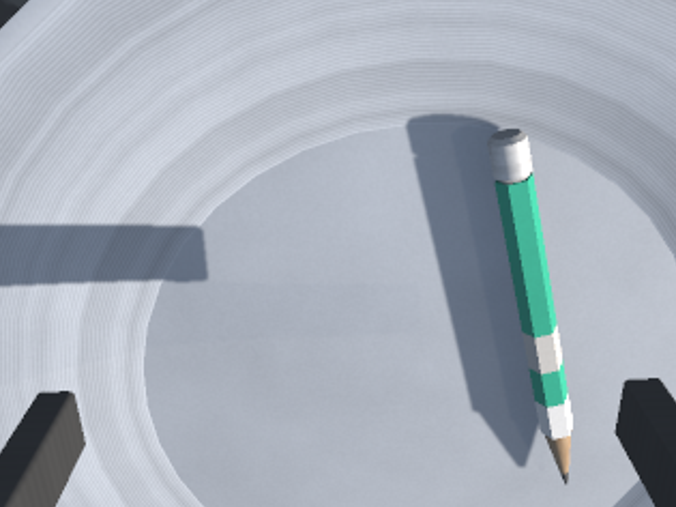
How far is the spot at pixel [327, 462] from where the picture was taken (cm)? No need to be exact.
The camera is 17 cm from the spot at pixel [327, 462].

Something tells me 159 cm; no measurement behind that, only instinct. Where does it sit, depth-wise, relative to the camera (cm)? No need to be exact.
About 17 cm.

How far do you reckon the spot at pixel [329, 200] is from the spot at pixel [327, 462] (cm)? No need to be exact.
Just about 7 cm.

